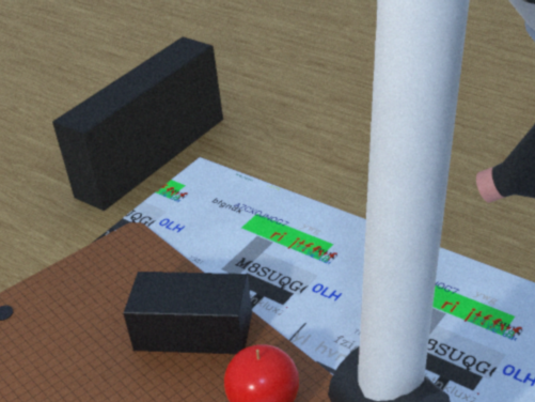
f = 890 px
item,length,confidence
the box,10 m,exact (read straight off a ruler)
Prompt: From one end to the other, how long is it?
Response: 10 m can't be right. It looks like about 0.123 m.

